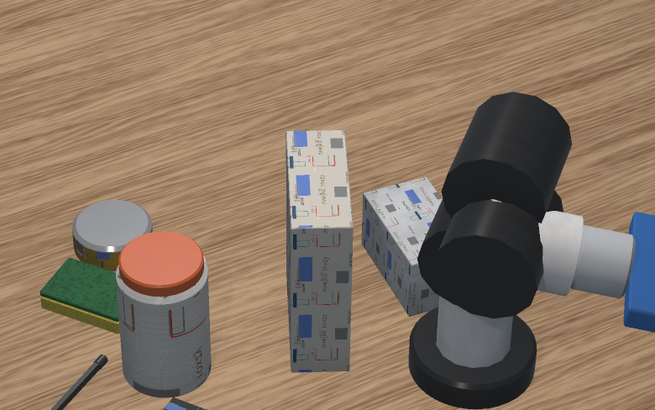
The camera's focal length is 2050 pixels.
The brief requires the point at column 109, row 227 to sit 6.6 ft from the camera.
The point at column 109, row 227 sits 7.1 ft from the camera.
